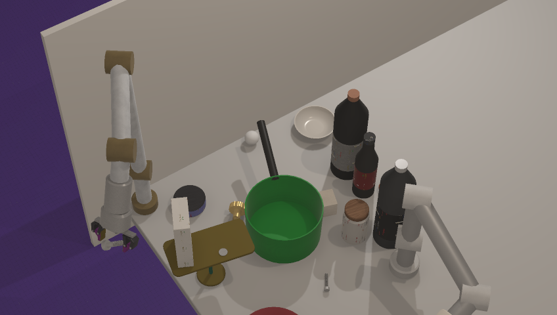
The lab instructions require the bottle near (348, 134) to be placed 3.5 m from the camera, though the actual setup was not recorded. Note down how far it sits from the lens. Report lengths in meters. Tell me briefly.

It's roughly 2.76 m from the lens.

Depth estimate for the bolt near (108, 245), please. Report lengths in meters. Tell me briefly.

The camera is 2.4 m from the bolt near (108, 245).

